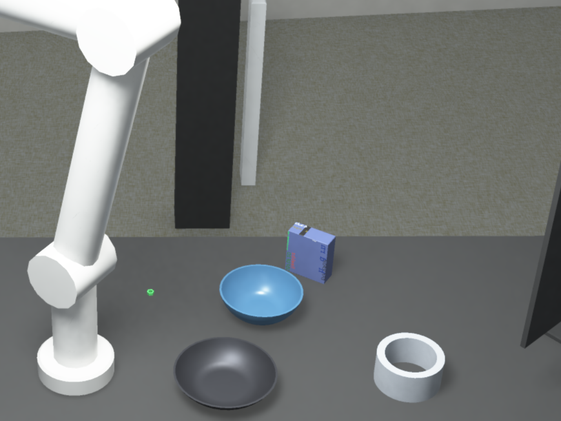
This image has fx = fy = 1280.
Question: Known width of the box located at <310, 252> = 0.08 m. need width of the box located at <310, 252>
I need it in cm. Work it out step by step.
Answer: Actual span = 8.0 cm (from the question)
No estimate is needed, so the answer is 8.0 cm.
